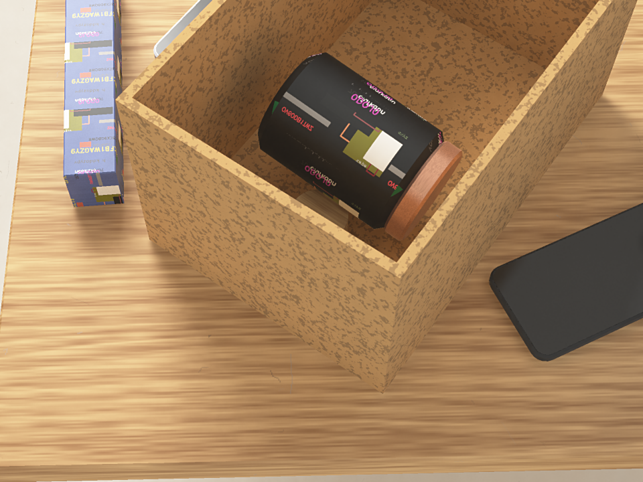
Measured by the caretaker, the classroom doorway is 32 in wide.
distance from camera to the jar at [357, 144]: 29.9 in
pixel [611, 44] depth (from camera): 32.2 in
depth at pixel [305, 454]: 30.3 in
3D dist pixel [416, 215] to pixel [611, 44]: 7.5 in
